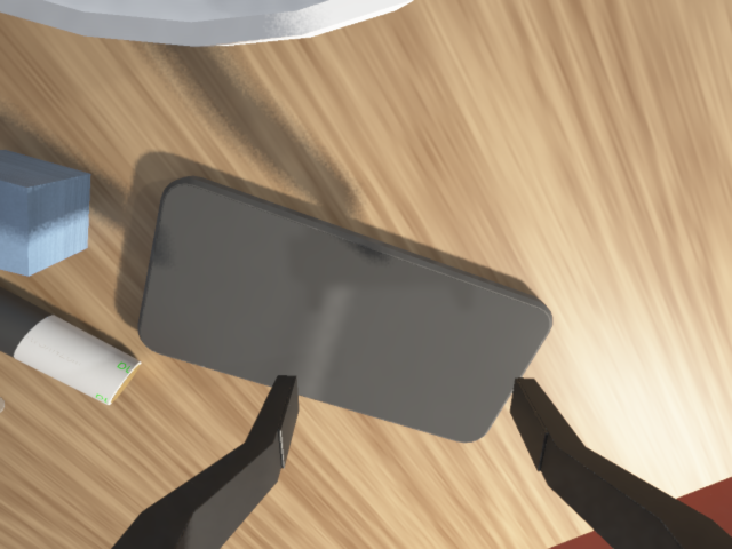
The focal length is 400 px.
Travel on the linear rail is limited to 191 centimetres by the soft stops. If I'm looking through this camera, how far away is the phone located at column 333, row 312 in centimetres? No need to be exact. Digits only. 14
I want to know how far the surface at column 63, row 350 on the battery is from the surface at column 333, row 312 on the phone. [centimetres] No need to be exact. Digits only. 10
